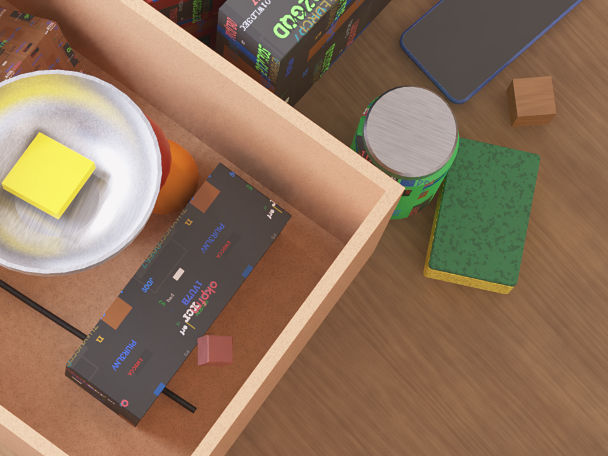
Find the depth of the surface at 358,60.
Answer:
I'd say 1.71m.
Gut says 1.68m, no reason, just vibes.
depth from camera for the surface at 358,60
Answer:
It's about 1.71m away.
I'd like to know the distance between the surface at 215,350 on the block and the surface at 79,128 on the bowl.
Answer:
I get 0.19m.
